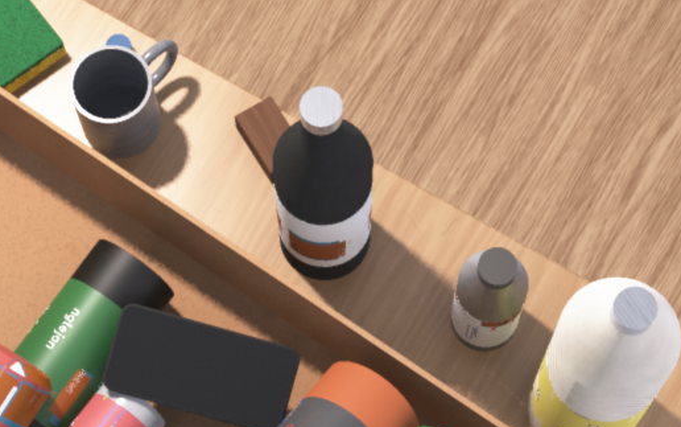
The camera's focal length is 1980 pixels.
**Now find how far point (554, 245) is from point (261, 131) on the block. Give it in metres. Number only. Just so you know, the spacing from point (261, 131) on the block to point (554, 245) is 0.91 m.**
0.91

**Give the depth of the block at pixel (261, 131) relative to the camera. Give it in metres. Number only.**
1.67

